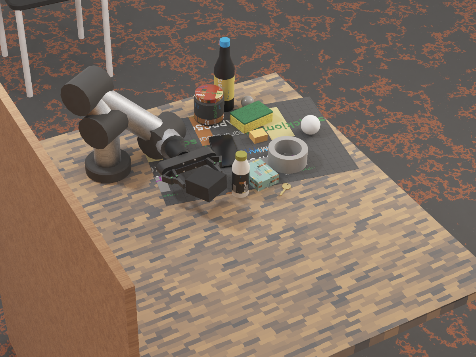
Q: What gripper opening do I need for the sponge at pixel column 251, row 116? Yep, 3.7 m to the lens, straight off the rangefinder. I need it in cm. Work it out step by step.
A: Distance from the camera = 370.0 cm (as stated)
Endpoints: (246, 105), (256, 128)
Apparent size = sqrt((256 - 246)^2 + (128 - 105)^2) = 25 px
Focal length ≈ 950 px
Physical size = distance from the camera * apparent size / focal length = 370.0 * 25 / 950 = 9.7 cm
